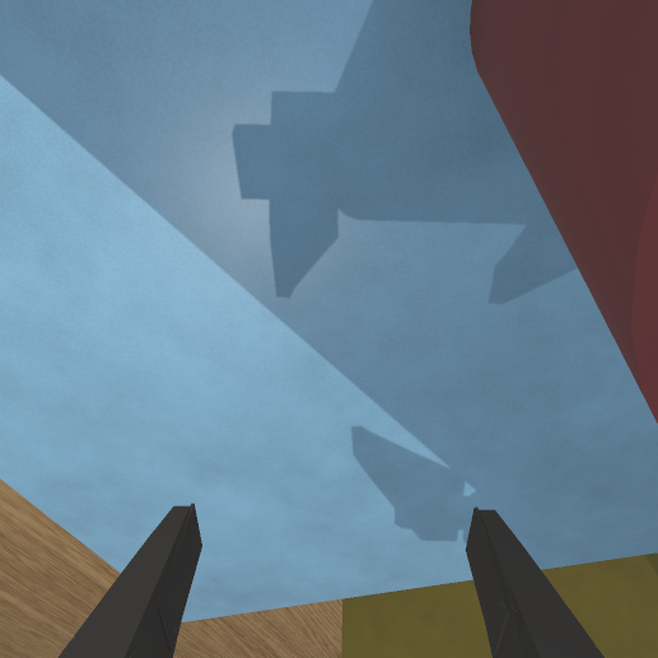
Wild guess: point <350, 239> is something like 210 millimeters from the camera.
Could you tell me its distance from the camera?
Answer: ~149 millimeters
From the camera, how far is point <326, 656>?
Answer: ~2357 millimeters
